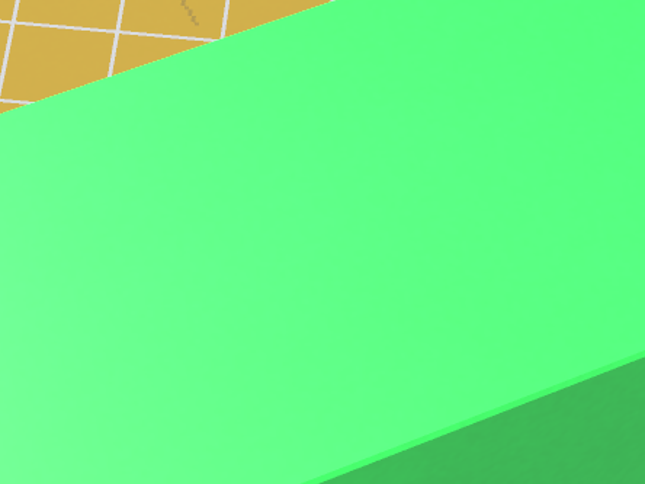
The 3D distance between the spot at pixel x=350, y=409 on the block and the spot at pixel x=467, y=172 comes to 1 inch.
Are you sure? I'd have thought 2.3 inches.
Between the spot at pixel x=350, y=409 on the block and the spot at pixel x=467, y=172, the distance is 1 inch.
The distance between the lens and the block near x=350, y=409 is 8.7 inches.
